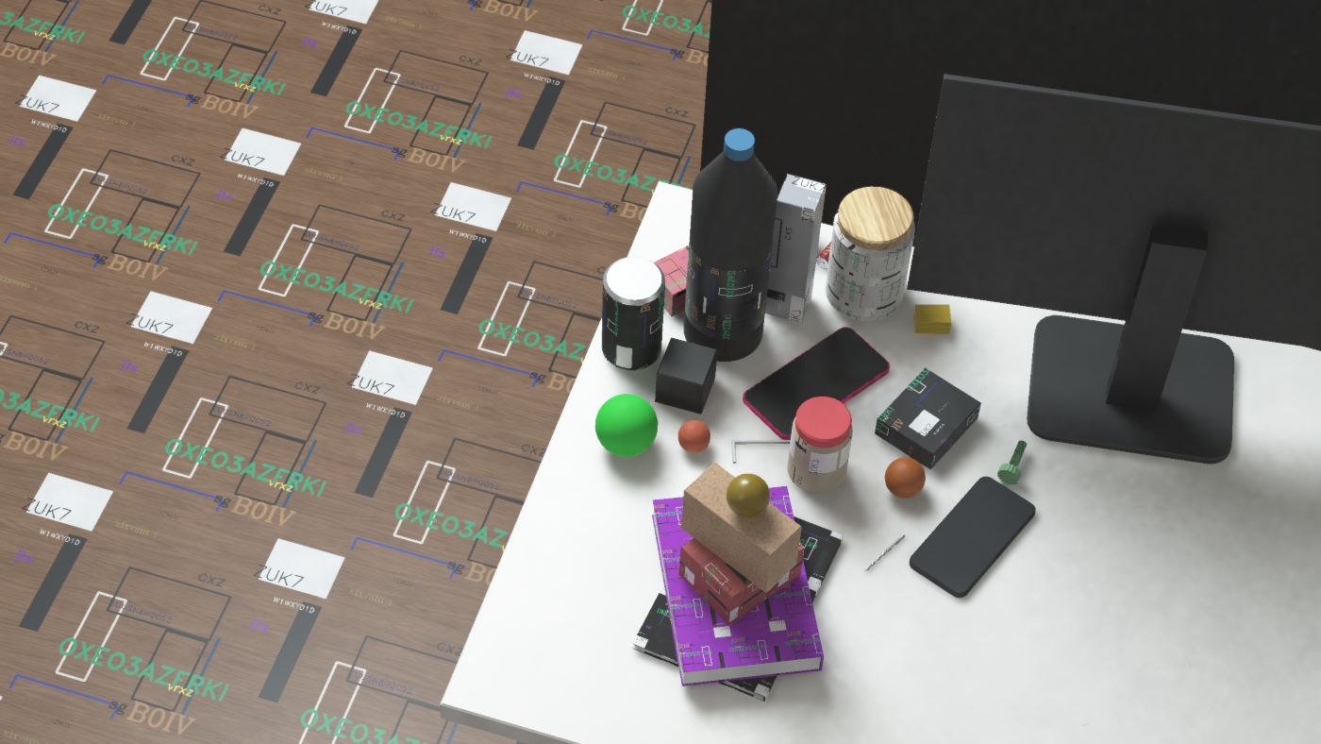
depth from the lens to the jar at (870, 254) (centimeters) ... 274
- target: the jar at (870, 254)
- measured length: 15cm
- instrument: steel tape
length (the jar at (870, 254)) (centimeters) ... 15
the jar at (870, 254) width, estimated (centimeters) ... 8
